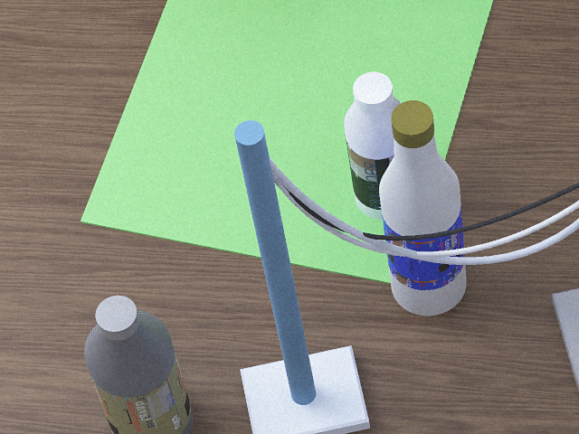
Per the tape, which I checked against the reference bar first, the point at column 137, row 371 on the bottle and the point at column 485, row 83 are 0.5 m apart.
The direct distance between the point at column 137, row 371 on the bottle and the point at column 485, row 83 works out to 0.5 m.
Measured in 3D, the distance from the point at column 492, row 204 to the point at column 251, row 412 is 0.3 m.
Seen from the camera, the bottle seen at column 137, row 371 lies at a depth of 1.9 m.
